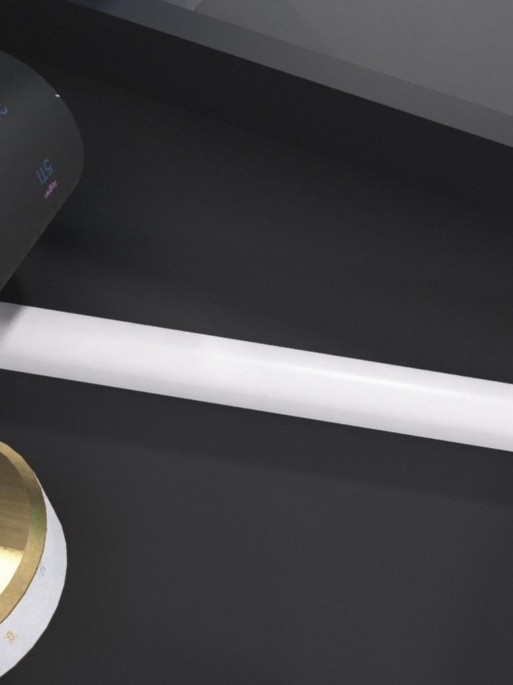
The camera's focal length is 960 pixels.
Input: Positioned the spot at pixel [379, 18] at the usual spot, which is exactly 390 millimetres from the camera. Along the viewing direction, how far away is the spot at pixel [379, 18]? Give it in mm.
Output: 390 millimetres, going by the figure you gave.
